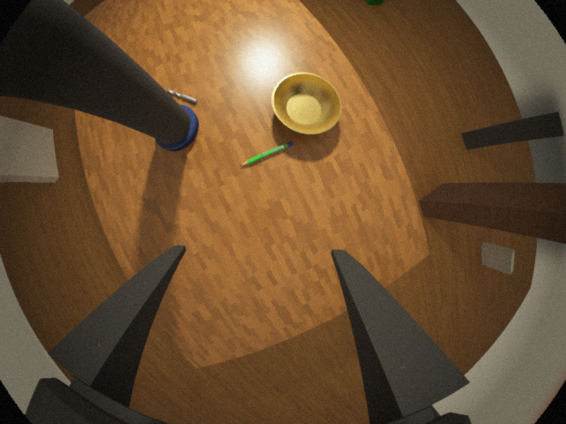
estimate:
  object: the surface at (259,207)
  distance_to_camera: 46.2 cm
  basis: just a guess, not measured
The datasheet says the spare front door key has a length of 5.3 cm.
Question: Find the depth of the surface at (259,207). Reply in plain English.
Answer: The surface at (259,207) sits about 36.3 cm away.

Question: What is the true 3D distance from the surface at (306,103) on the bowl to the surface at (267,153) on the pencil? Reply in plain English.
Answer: Somewhere around 12.5 cm.

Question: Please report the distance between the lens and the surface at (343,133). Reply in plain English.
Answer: 36.6 cm, roughly.

